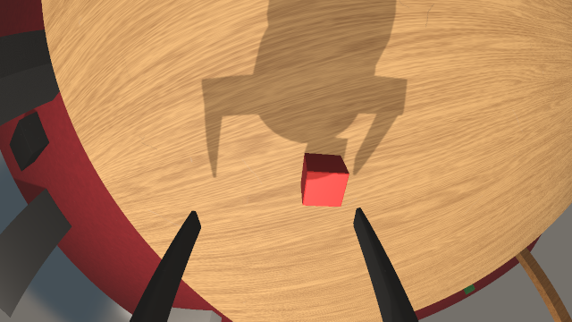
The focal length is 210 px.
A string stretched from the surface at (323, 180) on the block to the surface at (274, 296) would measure 22cm.
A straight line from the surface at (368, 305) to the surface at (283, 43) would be 38.3cm long.
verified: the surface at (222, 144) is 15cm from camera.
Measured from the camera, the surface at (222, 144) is 15cm away.
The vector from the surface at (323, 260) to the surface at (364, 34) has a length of 21.2cm.
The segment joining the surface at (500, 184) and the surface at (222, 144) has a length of 31.5cm.
